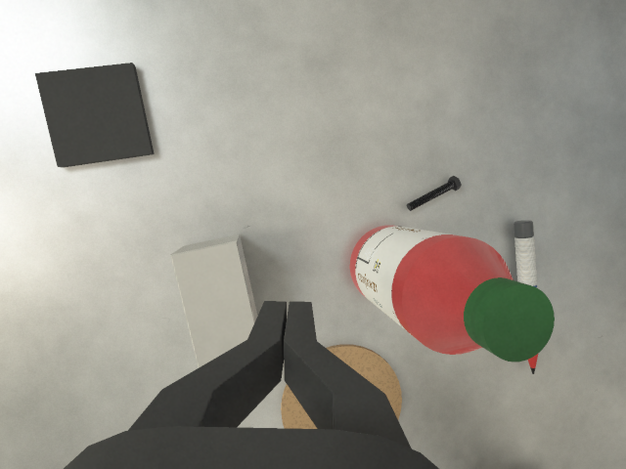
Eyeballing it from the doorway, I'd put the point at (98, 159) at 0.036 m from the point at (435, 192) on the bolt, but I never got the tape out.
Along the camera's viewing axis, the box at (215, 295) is 0.211 m out.
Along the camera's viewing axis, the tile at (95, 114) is 0.229 m out.
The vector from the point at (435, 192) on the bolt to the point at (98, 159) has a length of 0.225 m.
